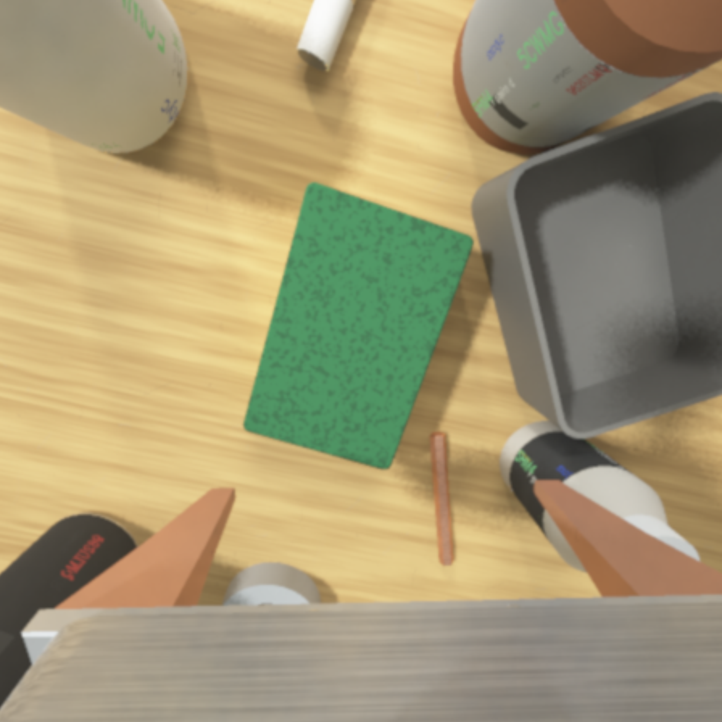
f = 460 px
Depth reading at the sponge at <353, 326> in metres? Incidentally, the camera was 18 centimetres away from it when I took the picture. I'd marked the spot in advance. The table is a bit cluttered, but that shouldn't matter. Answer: 0.18 meters.
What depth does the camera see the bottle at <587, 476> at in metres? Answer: About 0.178 meters.
